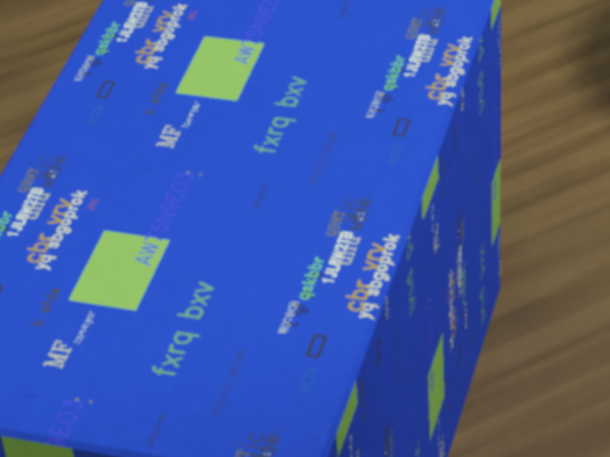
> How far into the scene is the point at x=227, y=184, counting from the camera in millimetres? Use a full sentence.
The point at x=227, y=184 sits 346 millimetres from the camera.
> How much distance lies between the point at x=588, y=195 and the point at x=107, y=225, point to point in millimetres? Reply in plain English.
Straight-line distance, the point at x=588, y=195 to the point at x=107, y=225: 149 millimetres.
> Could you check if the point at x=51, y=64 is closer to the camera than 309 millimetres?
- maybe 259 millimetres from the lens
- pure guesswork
no
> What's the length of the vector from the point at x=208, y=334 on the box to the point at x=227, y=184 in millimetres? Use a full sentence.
In the real scene, the point at x=208, y=334 on the box and the point at x=227, y=184 are separated by 35 millimetres, point to point.
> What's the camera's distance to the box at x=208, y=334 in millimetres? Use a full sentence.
The camera is separated from the box at x=208, y=334 by 320 millimetres.
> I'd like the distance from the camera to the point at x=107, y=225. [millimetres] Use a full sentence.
The point at x=107, y=225 has a depth from the camera of 340 millimetres.
